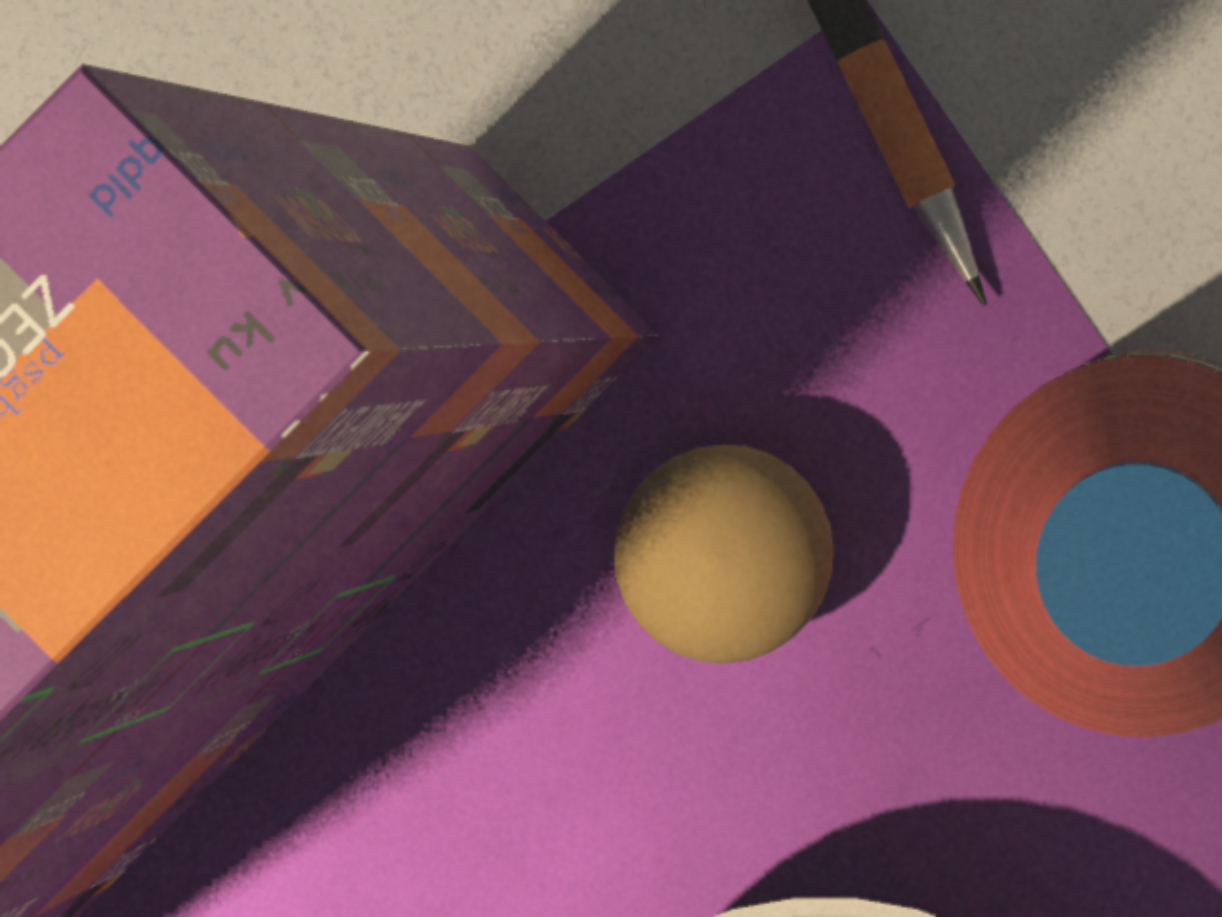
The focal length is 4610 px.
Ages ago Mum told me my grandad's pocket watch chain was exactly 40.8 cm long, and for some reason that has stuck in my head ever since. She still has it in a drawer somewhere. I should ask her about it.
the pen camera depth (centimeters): 85.6
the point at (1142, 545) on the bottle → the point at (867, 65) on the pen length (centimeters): 19.1
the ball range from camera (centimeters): 82.3
